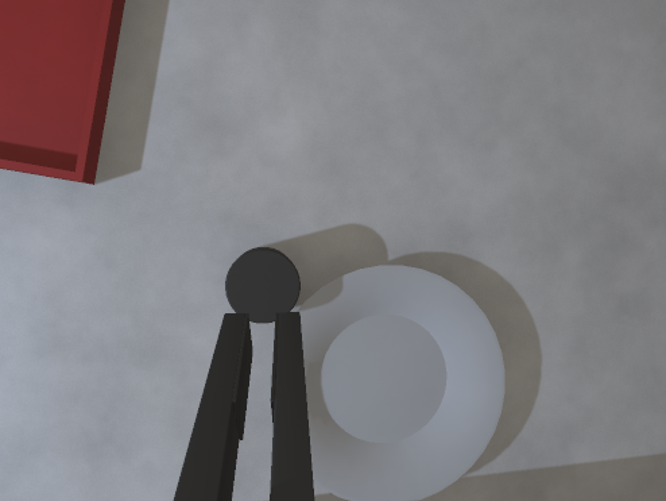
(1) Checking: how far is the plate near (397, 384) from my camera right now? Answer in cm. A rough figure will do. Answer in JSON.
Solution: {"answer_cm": 26}
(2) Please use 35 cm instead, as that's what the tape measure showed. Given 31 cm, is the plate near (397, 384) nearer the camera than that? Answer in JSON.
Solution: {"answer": false}
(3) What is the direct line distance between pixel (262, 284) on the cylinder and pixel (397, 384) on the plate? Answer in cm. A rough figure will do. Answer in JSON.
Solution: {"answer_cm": 16}
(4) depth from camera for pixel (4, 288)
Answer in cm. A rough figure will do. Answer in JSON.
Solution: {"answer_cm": 29}
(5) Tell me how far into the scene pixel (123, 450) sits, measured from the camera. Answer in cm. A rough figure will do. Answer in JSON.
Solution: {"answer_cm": 31}
